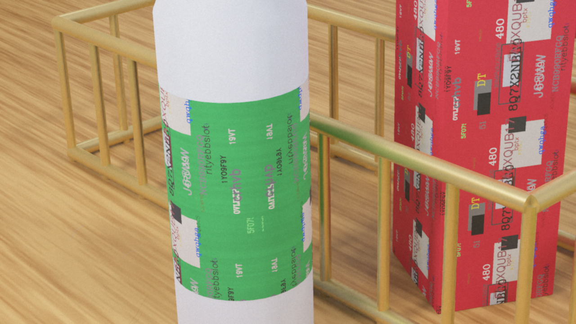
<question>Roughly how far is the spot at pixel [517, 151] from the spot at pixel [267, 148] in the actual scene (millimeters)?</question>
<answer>146 mm</answer>
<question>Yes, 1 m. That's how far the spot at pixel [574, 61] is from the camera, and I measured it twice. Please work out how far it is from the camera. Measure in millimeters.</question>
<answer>1000 mm</answer>
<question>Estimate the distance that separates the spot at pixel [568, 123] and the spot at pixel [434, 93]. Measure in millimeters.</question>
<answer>325 mm</answer>
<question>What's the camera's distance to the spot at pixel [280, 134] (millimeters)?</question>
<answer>534 mm</answer>
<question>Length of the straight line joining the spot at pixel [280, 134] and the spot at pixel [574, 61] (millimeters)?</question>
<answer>542 mm</answer>
